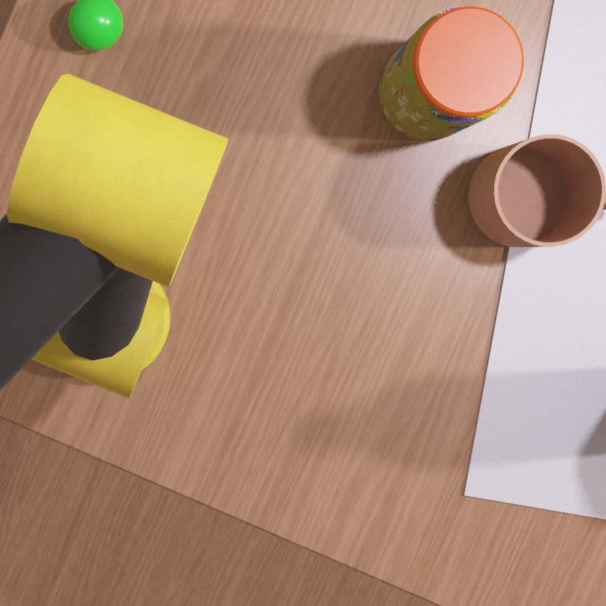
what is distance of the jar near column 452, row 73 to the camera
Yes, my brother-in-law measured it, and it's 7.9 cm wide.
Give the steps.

Actual size = 7.9 cm (your figure)
Edge pixels: (412, 35), (492, 115)
Size in pixels = √((492 - 412)² + (115 - 35)²) = 113 px
Focal length ≈ 1160 px
Depth = focal length × actual size / size in pixels = 1160 × 7.9 / 113 = 81.1 cm
